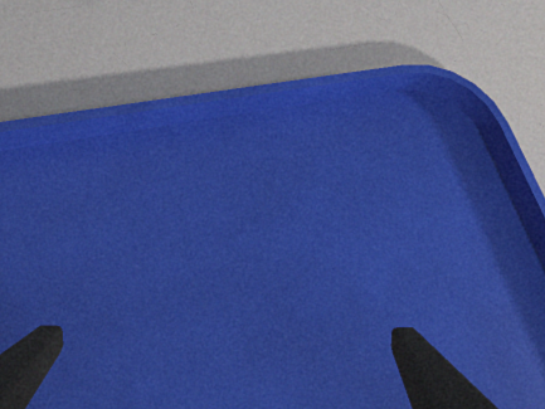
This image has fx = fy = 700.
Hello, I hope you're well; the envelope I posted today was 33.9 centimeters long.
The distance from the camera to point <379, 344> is 30.4 centimeters.
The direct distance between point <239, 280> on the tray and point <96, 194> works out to 7.3 centimeters.
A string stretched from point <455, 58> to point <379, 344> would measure 17.1 centimeters.
